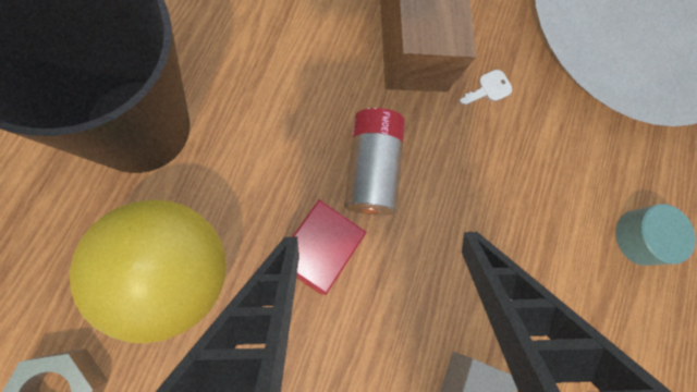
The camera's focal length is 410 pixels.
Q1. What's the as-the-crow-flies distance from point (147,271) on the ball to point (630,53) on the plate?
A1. 37.5 cm.

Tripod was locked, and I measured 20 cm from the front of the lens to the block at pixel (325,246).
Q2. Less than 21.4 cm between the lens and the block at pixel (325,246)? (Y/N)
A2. Y.

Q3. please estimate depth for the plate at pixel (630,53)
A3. 30.1 cm.

